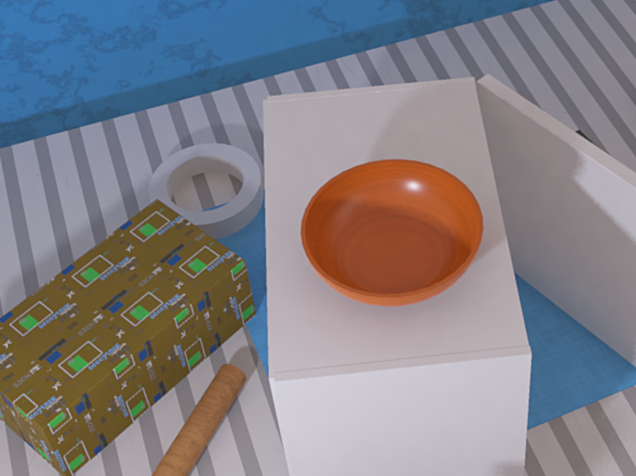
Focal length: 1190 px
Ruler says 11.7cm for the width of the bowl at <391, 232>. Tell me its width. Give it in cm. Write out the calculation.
Actual span = 11.7 cm (as stated)
Answer: 11.7 cm
